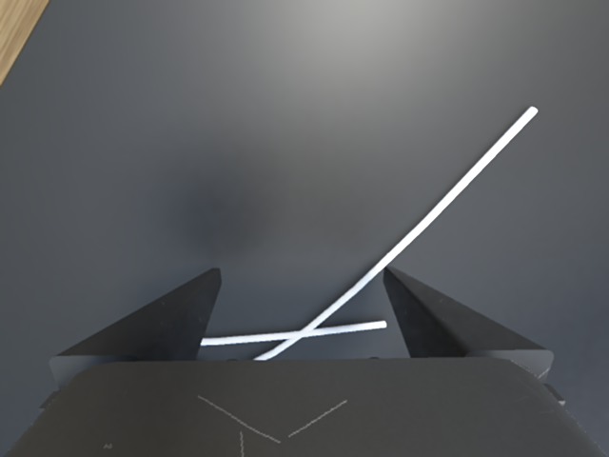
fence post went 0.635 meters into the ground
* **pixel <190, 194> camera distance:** 0.145 meters
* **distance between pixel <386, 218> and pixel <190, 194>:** 0.101 meters
